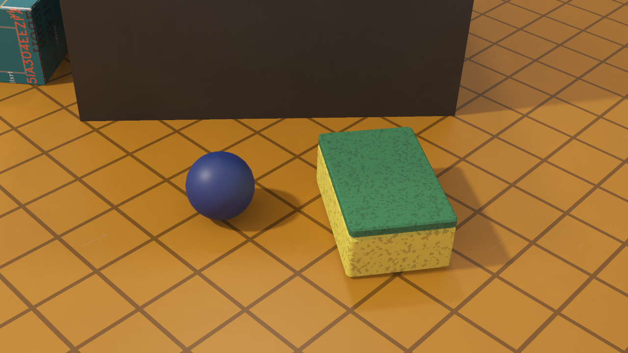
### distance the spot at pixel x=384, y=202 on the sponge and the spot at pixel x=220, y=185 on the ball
91 millimetres

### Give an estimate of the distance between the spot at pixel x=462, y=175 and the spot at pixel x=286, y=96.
131 millimetres

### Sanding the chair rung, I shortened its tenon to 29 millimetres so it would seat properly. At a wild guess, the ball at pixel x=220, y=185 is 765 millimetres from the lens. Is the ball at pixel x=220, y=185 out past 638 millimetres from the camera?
no

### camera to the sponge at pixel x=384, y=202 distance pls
428 millimetres

